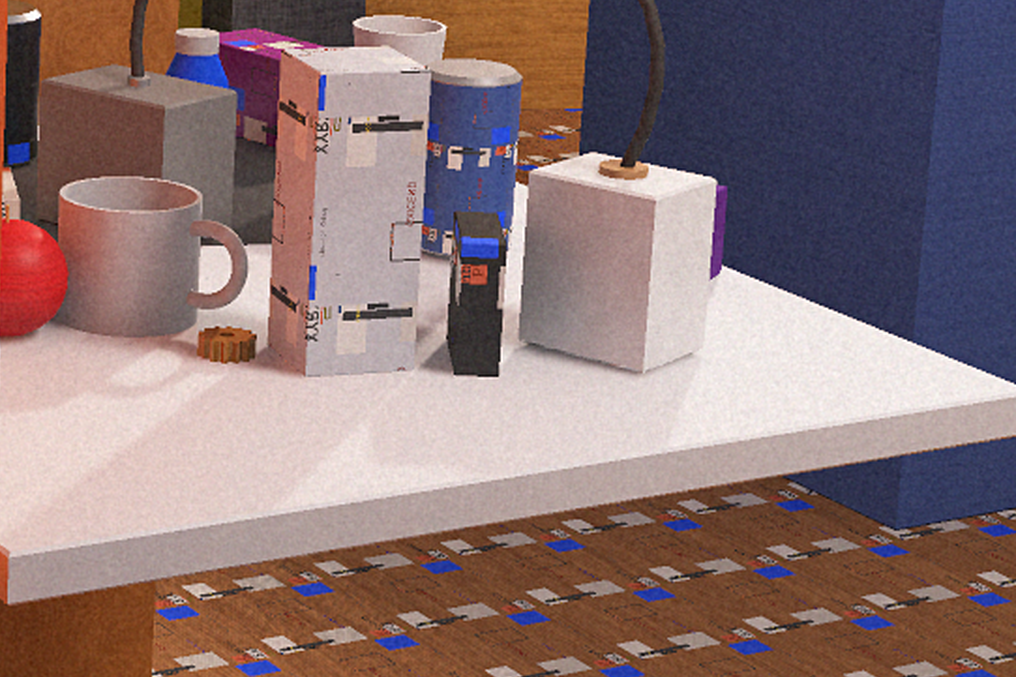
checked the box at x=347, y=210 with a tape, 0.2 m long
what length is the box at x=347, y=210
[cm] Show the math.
Physical span = 20.0 cm (your figure)
No estimate is needed, so the answer is 20.0 cm.
